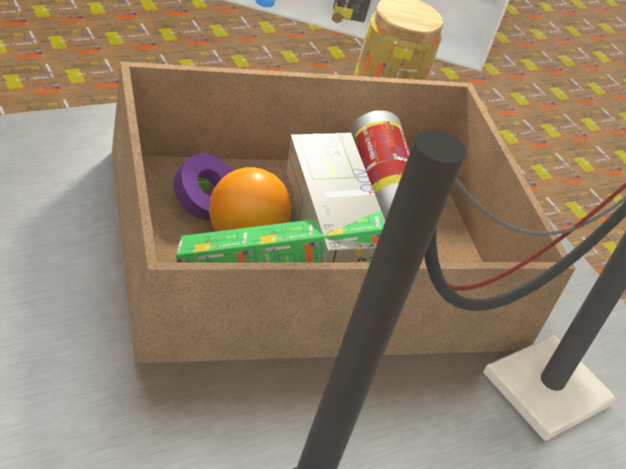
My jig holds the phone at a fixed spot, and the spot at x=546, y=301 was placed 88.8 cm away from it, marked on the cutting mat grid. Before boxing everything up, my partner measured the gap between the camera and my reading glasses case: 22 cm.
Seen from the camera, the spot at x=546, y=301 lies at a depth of 88.8 cm.
